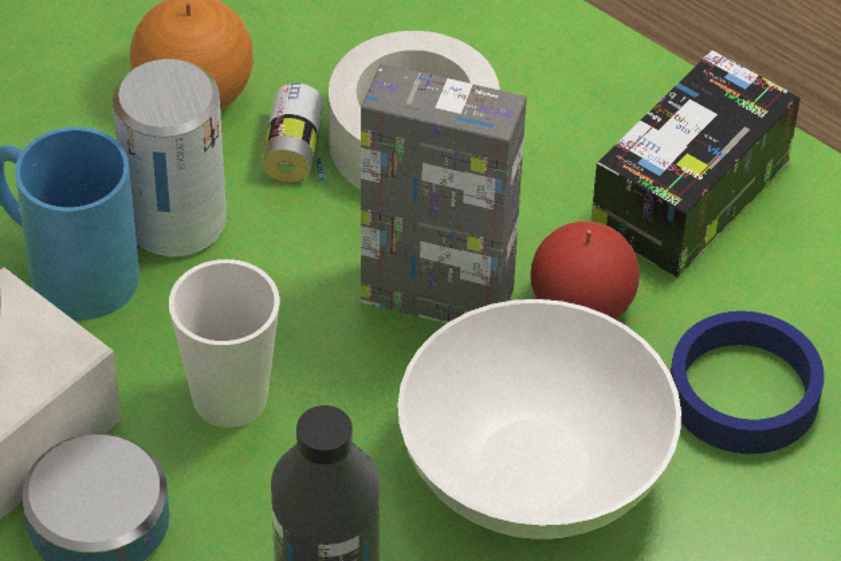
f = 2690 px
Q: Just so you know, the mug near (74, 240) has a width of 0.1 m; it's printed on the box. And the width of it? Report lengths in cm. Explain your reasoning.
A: Real size ≈ 10.0 cm (as stated)
Answer: 10.0 cm
